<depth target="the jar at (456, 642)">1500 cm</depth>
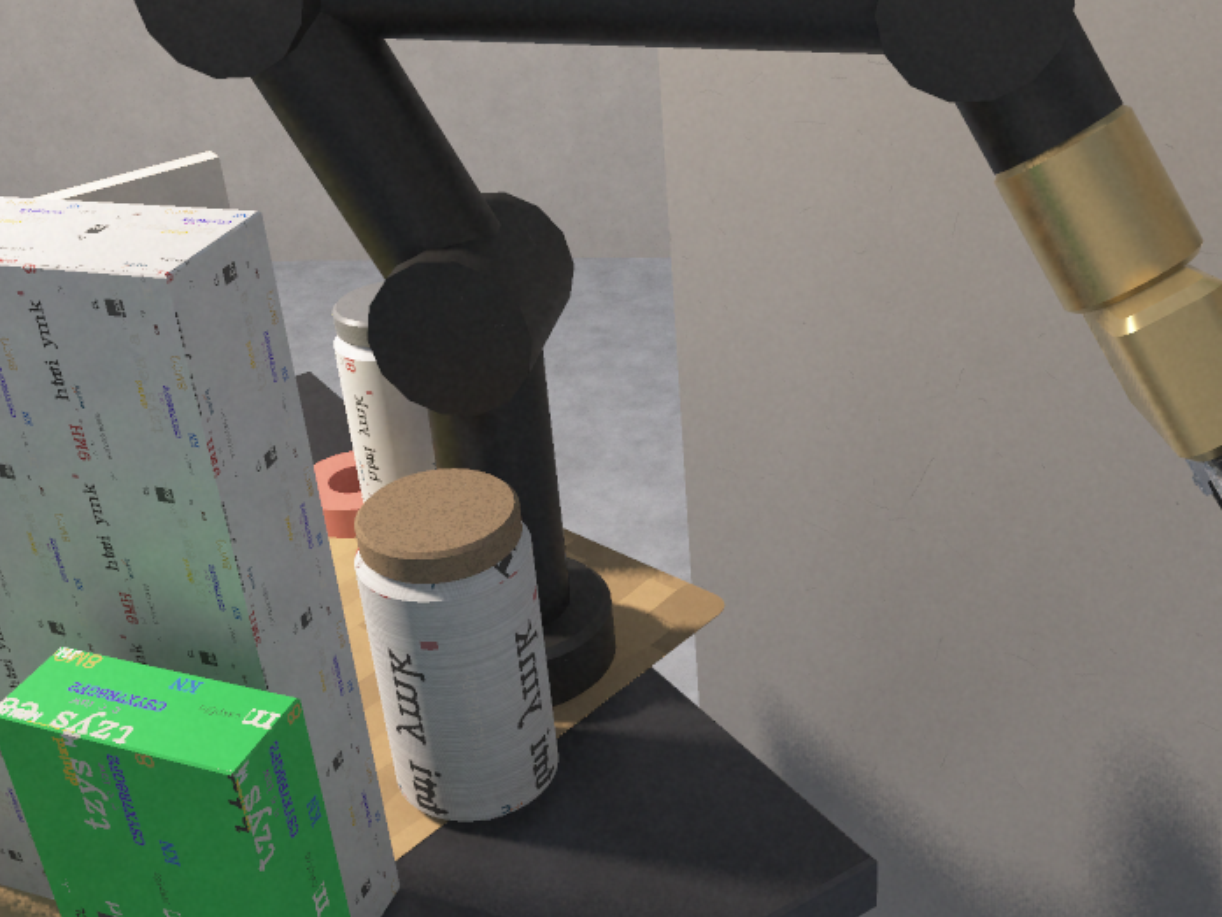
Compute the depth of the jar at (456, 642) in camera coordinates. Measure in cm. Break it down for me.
1500 cm can't be right, so I'll go by the picture.
Real size ~ 7.1 cm
Endpoints: (371, 656), (542, 634)
Size in the image = sqrt((542 - 371)**2 + (656 - 634)**2) = 172 px
Focal length ~ 1500 px
Distance = focal length * real size / size in the image = 1500 * 7.1 / 172 = 61.9 cm
